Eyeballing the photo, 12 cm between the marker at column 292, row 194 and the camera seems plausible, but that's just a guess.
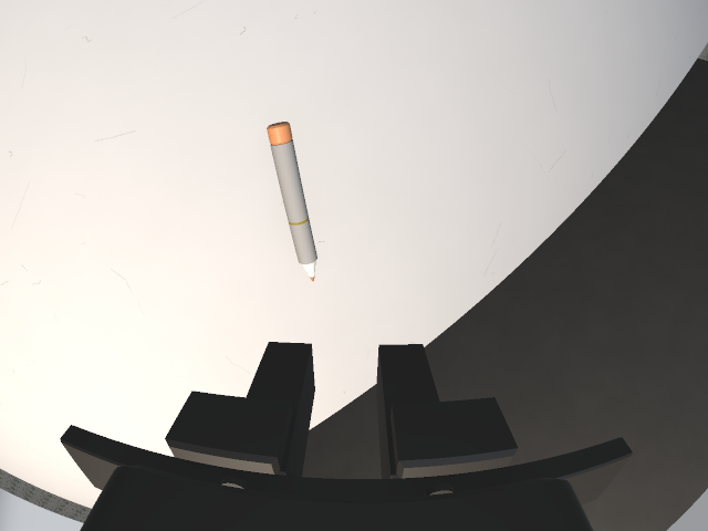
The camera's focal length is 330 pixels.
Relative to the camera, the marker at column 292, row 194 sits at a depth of 15.8 cm.
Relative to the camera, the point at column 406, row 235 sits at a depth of 20.7 cm.
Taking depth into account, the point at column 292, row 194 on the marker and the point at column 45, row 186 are 14 cm apart.
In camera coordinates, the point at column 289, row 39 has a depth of 12.7 cm.
